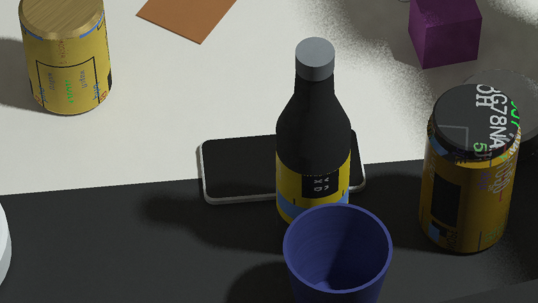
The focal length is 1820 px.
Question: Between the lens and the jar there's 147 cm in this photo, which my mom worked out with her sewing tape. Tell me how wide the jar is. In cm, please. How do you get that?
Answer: Depth = 147.0 cm, as given
Edges: (424, 161), (514, 174)
Apparent size = √((514 − 424)² + (174 − 161)²) = 91 px
Real size = depth × apparent size ÷ focal length = 147.0 × 91 ÷ 1820 = 7.3 cm
